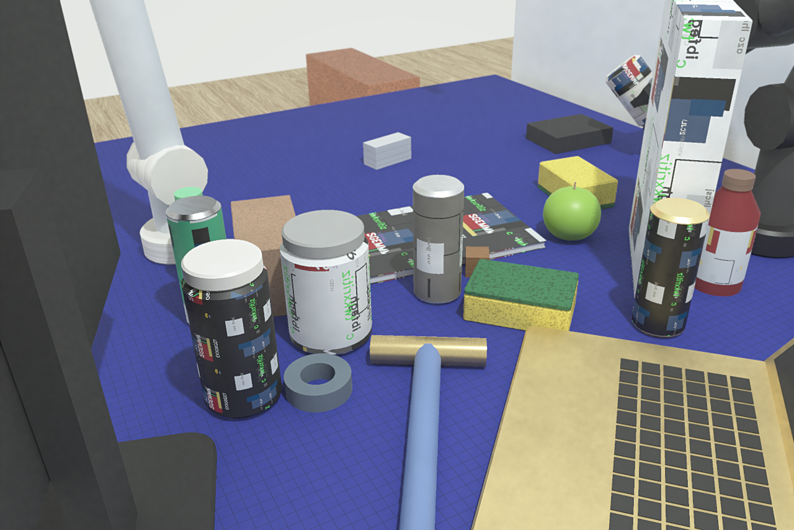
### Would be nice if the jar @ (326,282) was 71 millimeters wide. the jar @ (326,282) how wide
80 millimeters.

